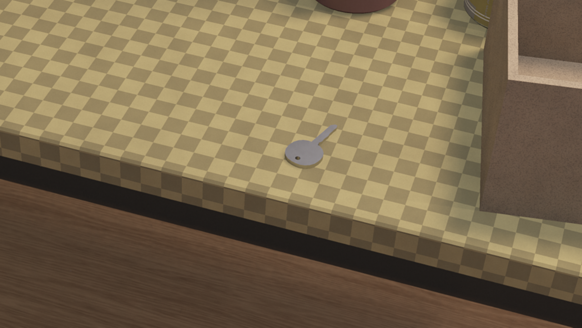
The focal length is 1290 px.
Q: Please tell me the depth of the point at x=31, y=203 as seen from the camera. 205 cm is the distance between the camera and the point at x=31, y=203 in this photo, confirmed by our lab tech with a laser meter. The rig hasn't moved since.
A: 205 cm
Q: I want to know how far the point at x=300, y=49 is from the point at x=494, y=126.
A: 22.2 cm
